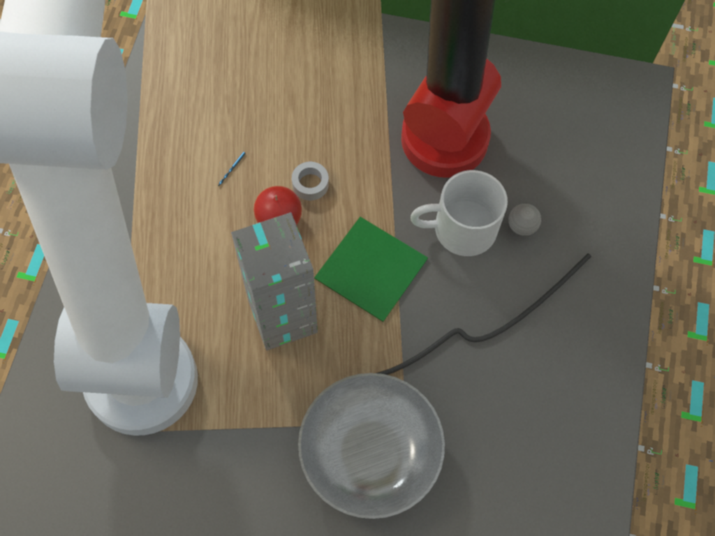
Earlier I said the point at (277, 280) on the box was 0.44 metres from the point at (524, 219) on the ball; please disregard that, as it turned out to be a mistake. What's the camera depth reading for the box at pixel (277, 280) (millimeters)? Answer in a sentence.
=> The box at pixel (277, 280) sits about 996 mm away.
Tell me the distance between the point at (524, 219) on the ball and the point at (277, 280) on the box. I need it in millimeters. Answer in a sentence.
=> I'd say 384 mm.
